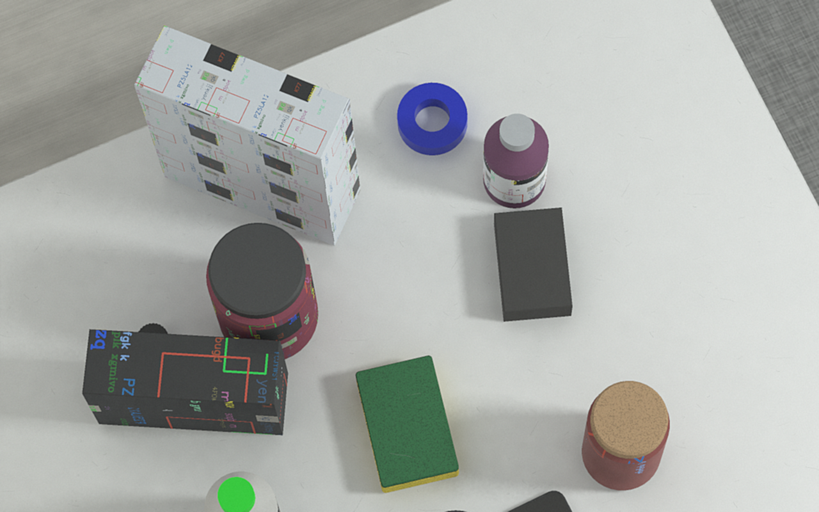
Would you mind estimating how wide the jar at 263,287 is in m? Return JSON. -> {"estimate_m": 0.09}
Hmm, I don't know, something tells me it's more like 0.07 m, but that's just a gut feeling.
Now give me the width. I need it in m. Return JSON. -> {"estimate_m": 0.09}
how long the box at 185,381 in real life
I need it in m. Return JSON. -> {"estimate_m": 0.18}
